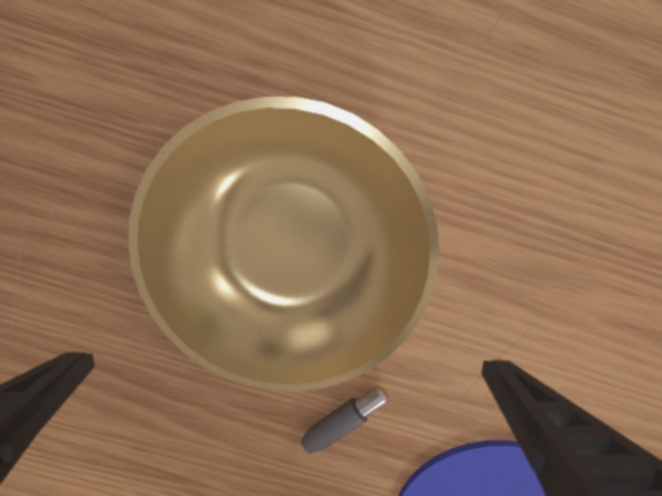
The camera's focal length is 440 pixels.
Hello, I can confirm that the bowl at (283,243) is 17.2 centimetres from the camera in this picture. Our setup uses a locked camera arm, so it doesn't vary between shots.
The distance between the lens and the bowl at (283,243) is 17.2 centimetres.
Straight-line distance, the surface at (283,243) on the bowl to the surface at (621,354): 15 centimetres.
